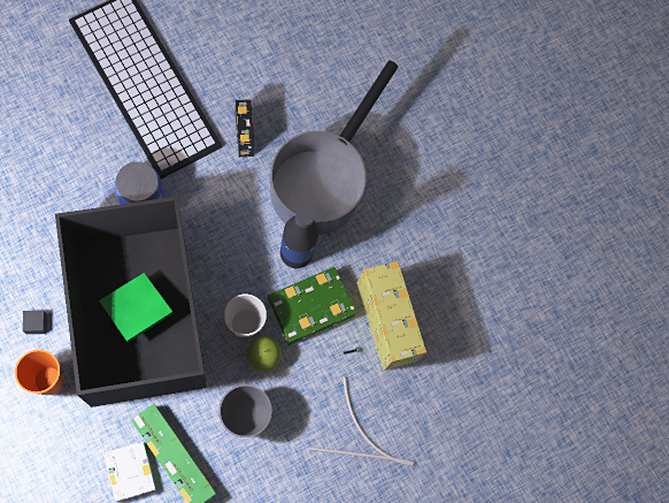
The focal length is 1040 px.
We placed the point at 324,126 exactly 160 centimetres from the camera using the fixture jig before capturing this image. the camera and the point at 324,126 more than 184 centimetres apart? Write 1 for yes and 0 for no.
0
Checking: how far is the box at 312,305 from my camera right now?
~150 centimetres.
